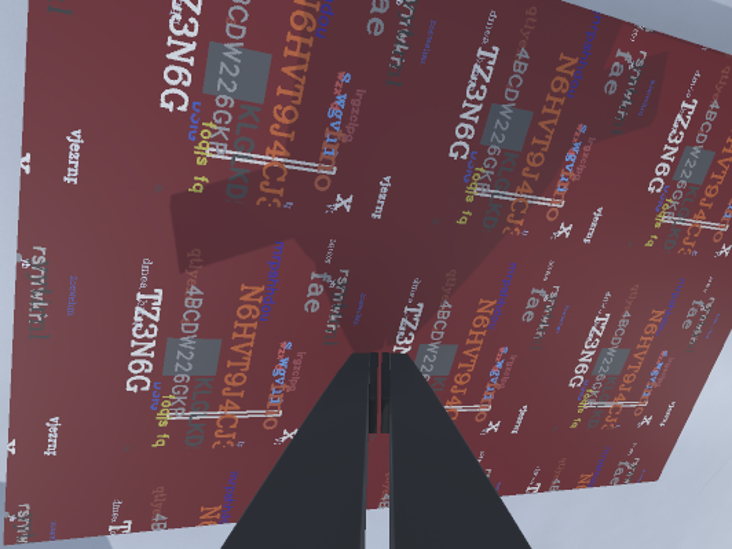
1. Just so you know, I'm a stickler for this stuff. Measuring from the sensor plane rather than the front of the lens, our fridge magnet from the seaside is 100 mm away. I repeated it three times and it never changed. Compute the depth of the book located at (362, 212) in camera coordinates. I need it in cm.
About 16.5cm
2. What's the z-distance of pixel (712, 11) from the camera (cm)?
About 20.3cm
